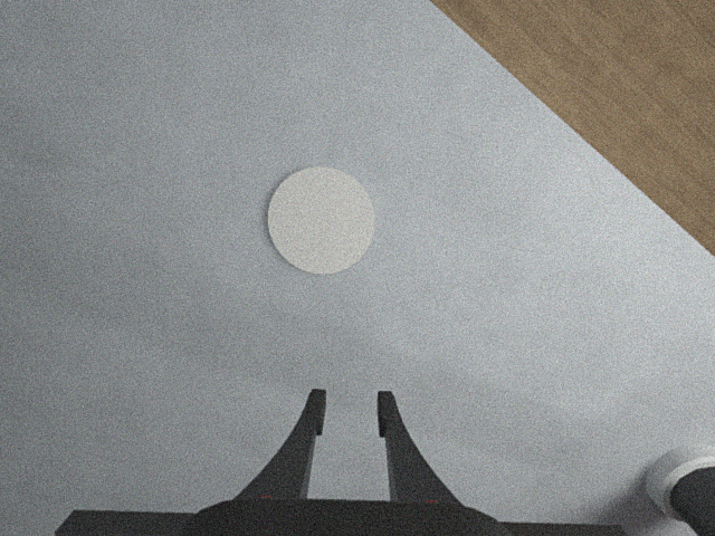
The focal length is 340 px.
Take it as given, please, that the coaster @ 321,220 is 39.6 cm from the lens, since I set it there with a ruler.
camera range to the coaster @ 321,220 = 39.6 cm
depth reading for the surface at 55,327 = 44.9 cm
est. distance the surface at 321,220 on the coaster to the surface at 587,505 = 56.9 cm
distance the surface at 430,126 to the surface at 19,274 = 53.3 cm
